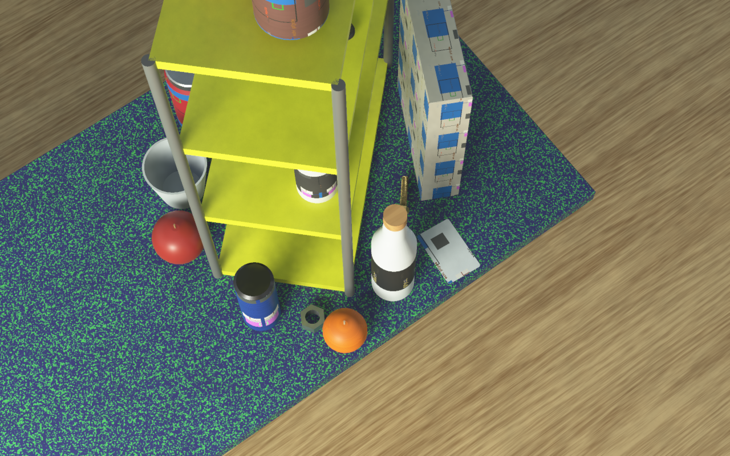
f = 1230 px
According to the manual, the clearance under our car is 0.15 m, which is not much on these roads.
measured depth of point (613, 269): 2.5 m
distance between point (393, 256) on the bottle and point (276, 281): 0.22 m
